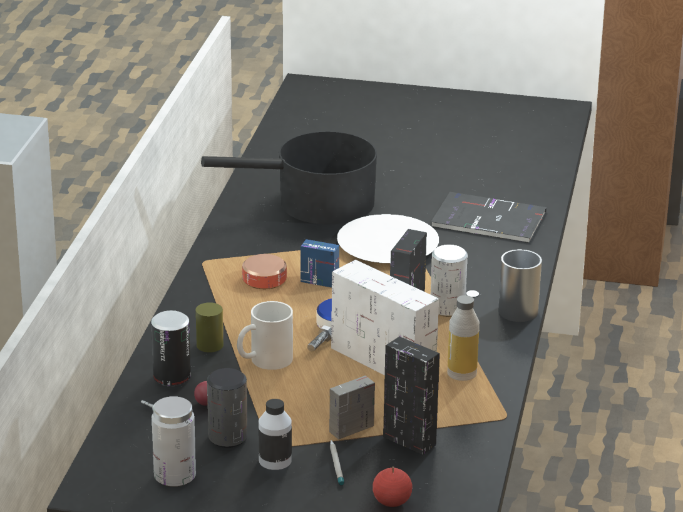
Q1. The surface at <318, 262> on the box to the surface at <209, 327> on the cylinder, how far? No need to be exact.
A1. 0.3 m

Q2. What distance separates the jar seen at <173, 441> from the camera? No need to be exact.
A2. 3.3 m

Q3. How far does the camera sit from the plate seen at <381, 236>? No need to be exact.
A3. 4.1 m

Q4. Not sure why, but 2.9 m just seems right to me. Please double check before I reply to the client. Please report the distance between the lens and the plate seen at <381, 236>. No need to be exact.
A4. 4.1 m

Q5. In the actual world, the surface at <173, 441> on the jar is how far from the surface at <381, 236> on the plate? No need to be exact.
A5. 0.9 m

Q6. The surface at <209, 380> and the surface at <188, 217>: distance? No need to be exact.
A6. 1.2 m

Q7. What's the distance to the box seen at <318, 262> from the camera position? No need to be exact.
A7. 3.9 m

